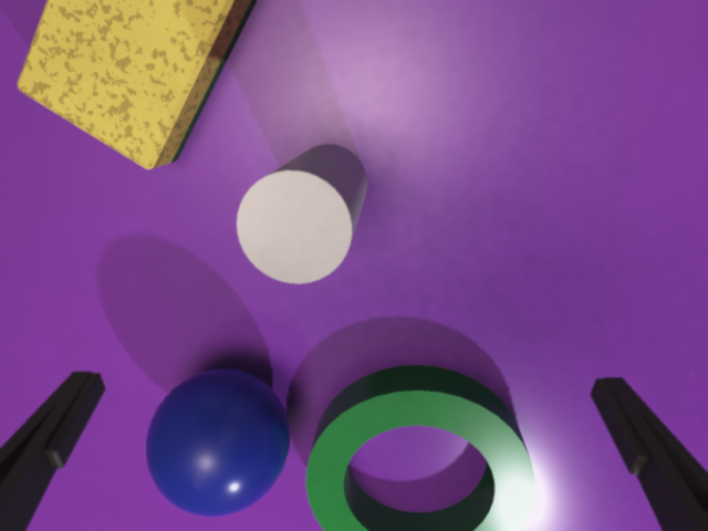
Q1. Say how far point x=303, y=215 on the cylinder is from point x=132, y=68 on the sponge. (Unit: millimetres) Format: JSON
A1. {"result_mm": 105}

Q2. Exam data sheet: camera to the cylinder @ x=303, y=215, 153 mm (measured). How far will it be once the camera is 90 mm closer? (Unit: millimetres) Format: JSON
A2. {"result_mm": 63}

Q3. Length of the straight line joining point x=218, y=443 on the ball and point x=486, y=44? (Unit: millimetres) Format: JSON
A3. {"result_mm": 201}

